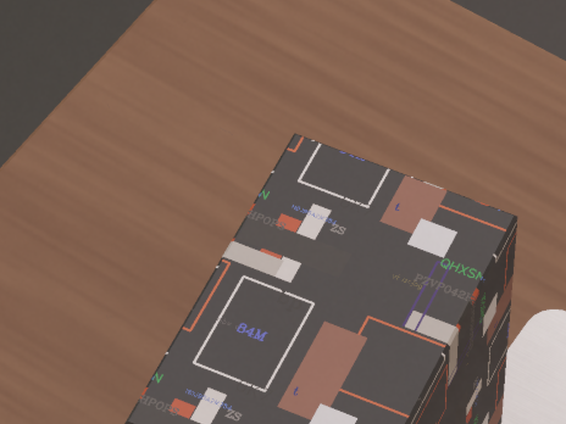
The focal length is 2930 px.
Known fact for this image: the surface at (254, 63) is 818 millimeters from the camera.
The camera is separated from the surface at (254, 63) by 818 millimeters.
